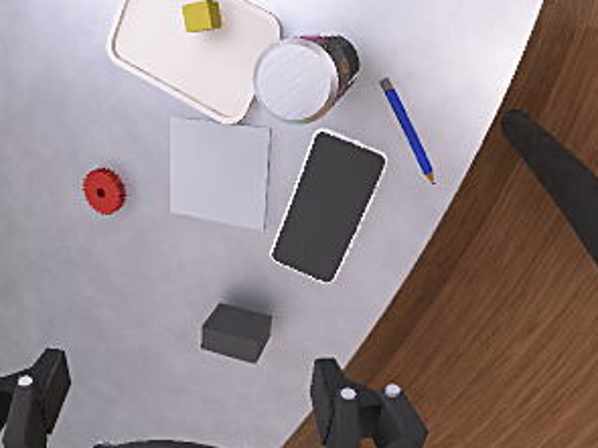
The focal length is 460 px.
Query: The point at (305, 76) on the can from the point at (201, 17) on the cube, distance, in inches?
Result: It comes to 6.3 inches.
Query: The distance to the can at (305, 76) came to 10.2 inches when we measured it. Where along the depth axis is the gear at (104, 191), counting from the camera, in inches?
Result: It's 18.8 inches away.
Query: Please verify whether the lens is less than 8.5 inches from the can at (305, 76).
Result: No.
